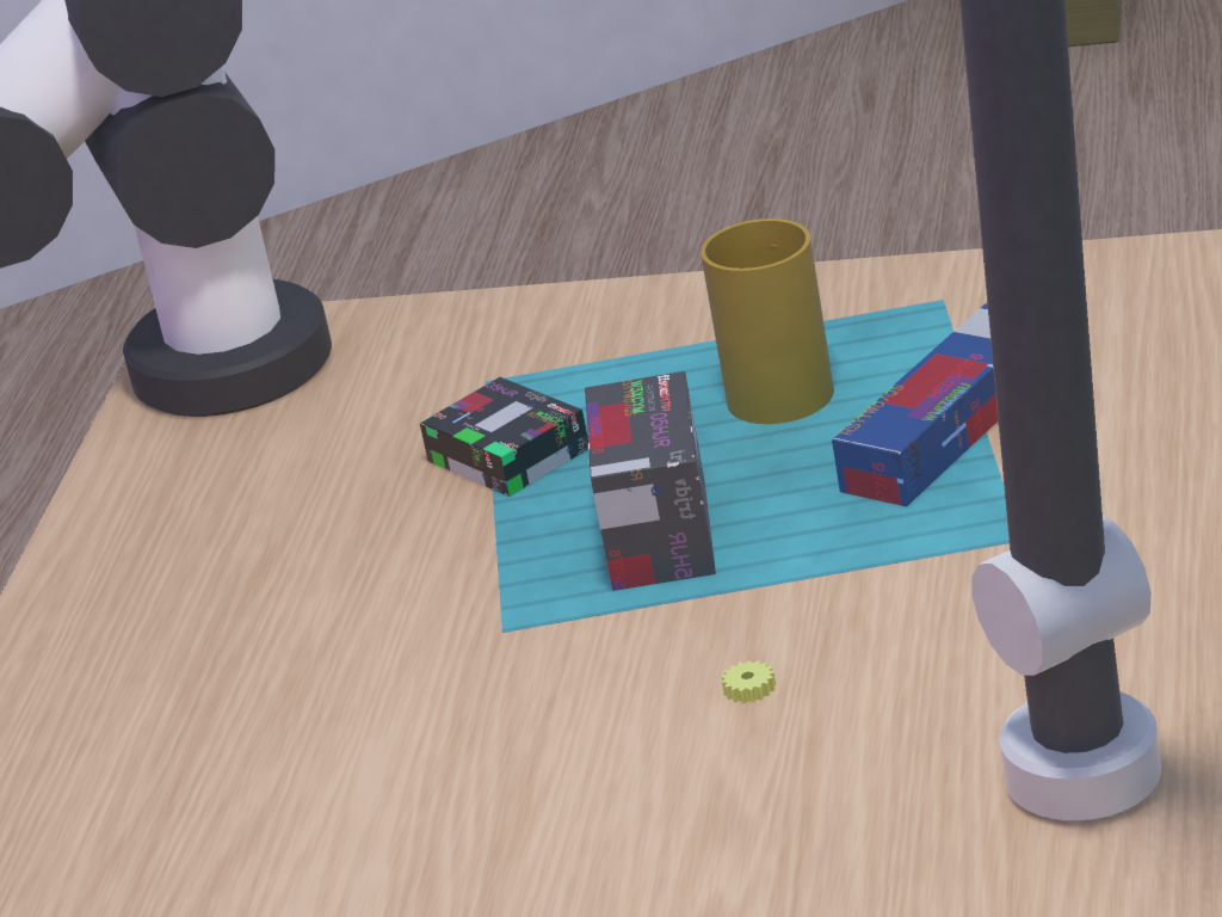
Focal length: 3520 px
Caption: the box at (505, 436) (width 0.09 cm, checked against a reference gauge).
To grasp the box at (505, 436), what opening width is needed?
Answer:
It looks closer to 0.09 metres, so I'd double-check that 0.09 cm.
